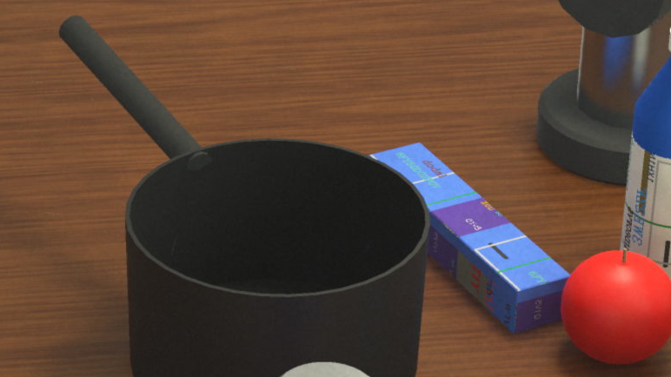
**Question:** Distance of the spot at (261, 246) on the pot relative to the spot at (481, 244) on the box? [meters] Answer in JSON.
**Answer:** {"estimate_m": 0.15}

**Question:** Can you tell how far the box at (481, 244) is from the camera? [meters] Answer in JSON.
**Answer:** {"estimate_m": 1.92}

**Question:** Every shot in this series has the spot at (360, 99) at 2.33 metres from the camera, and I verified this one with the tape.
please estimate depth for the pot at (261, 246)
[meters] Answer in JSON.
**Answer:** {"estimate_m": 2.06}

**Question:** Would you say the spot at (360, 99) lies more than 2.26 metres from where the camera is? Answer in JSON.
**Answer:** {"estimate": true}

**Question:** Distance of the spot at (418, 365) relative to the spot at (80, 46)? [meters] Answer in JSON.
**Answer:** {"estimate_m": 0.36}

